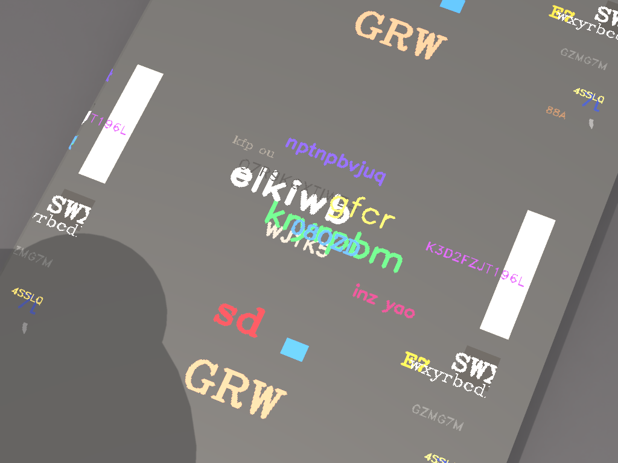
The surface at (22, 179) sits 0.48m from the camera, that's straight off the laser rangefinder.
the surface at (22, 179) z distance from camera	0.48m.
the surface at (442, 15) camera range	0.49m.
